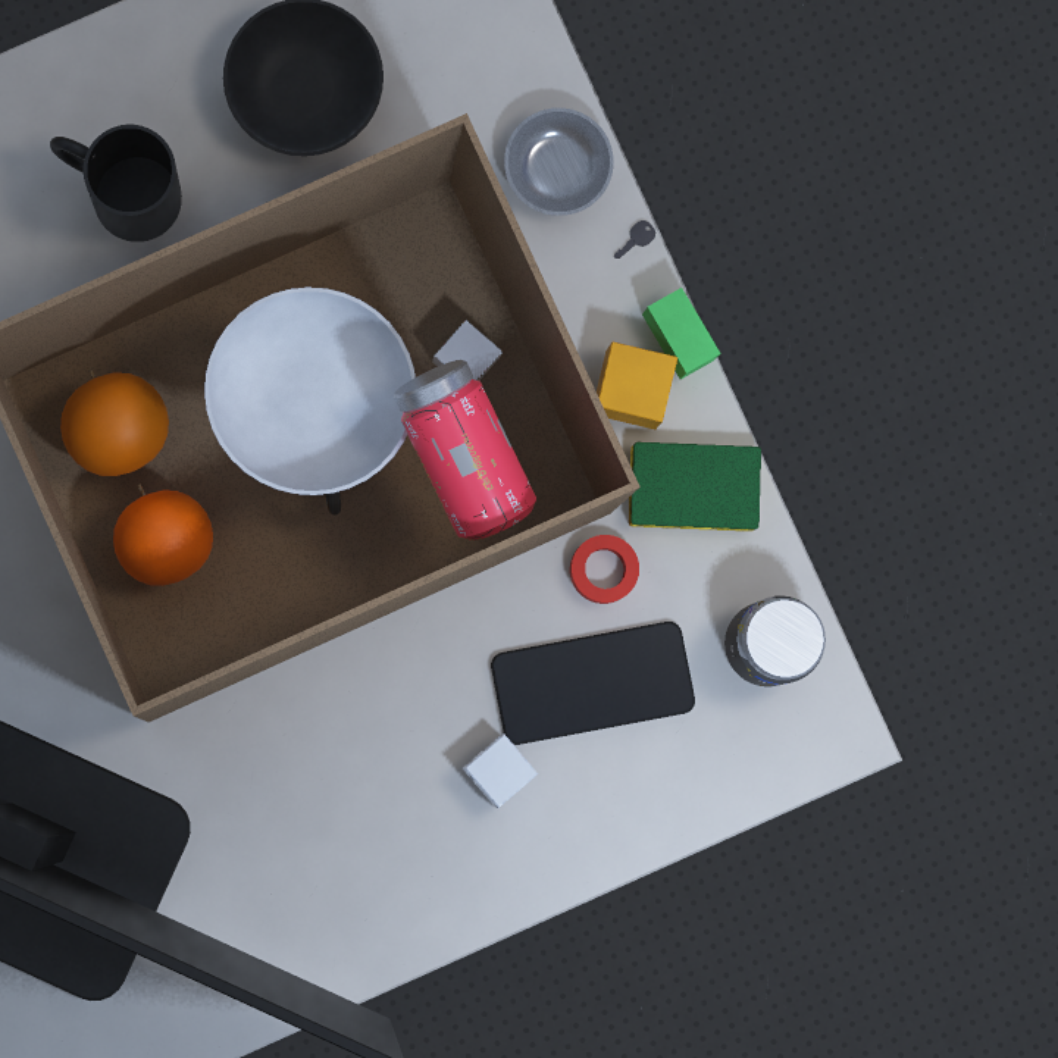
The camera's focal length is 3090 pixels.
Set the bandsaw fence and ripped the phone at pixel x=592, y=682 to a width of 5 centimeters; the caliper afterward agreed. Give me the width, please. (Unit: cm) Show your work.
True size = 5.0 cm (given)
So the width is 5.0 cm.
